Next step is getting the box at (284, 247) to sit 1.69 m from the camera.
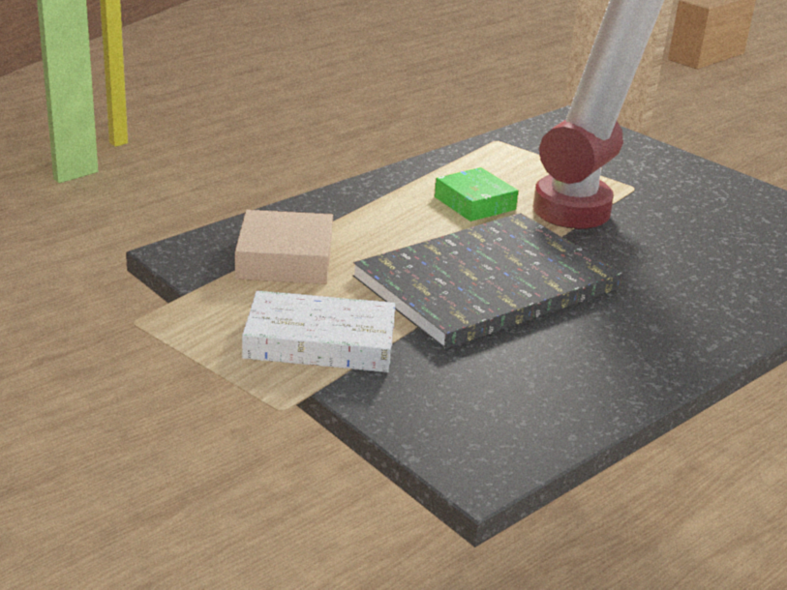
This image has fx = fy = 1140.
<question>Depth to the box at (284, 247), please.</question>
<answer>About 1.24 m.</answer>
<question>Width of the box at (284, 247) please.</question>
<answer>About 0.1 m across.</answer>
